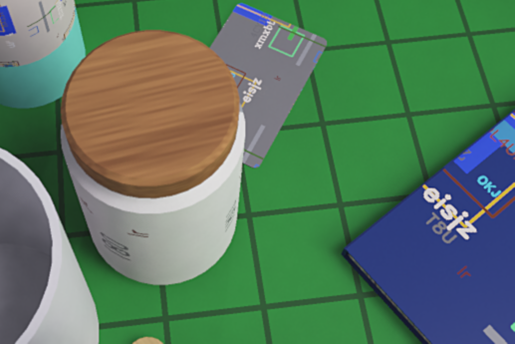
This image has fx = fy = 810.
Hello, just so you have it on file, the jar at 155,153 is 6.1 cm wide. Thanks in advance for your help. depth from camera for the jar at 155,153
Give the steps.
Physical span = 6.1 cm (given)
Endpoints: (65, 157), (242, 157)
Span in the image = 242 - 65 = 177 px
Distance = focal length · physical span / span in the image = 810 · 6.1 / 177 = 27.9 cm
